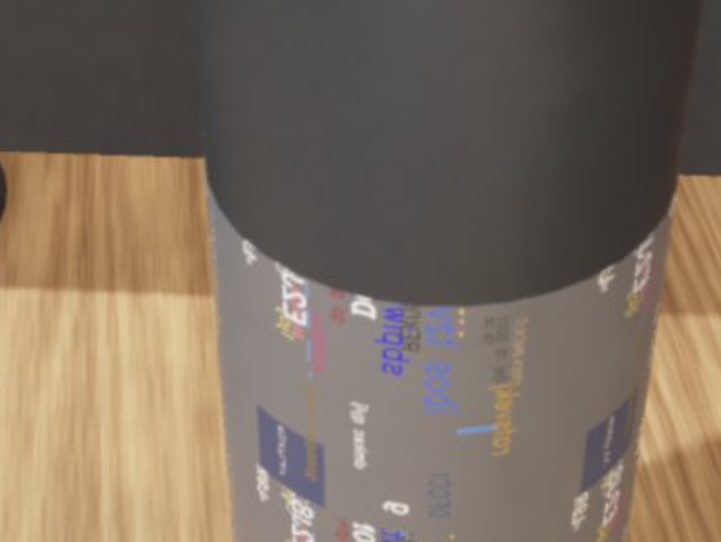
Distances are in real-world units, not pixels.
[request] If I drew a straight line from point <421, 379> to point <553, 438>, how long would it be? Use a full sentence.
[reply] The vector from point <421, 379> to point <553, 438> has a length of 2.8 cm.
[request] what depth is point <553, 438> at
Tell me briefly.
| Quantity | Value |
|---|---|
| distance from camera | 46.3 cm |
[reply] The camera sees point <553, 438> at a depth of 46.3 cm.
